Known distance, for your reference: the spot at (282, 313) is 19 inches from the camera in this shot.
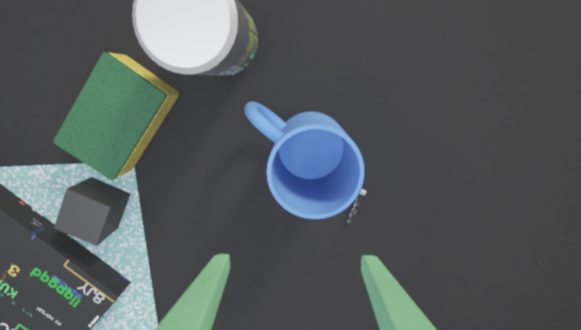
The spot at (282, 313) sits 19 inches from the camera.
